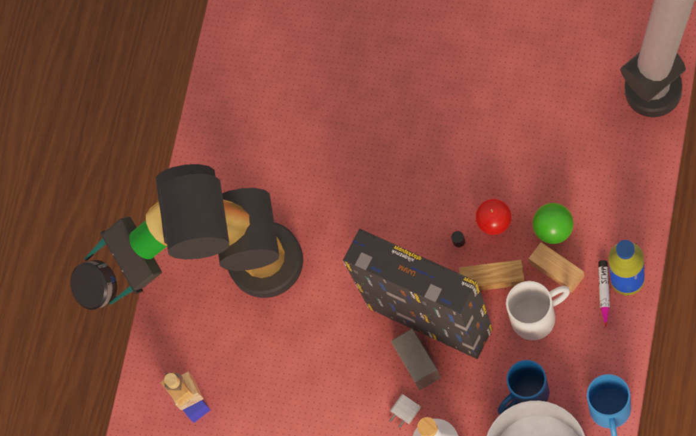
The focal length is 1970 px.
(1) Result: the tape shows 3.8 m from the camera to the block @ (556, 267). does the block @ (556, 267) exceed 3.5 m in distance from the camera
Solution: Yep.
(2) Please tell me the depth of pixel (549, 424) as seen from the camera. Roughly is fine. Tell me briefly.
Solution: Depth: 3.7 m.
